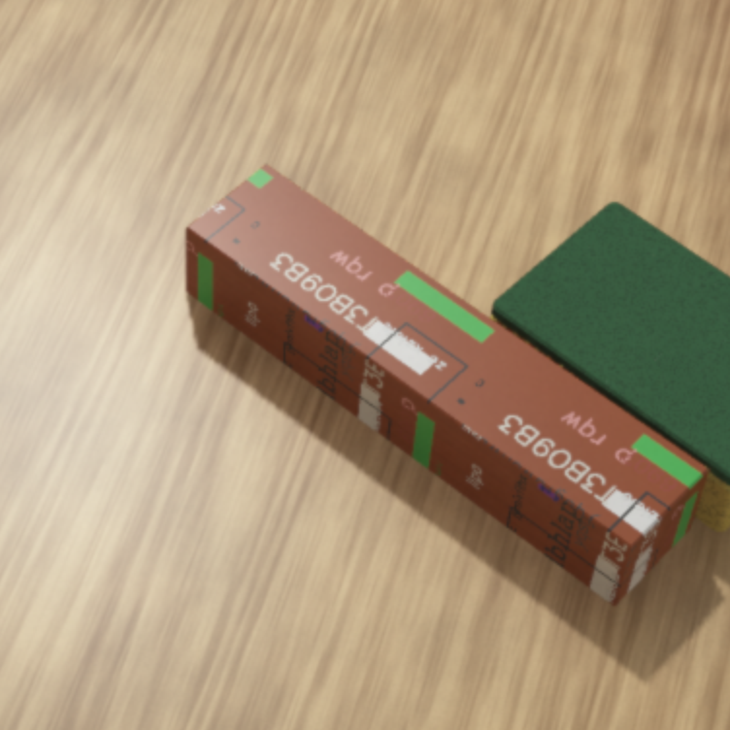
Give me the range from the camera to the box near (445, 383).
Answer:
75.8 cm.
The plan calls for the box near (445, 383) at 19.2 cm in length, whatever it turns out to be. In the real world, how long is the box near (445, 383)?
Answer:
20.2 cm.
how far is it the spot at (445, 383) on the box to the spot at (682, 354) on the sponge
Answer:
8.4 cm.
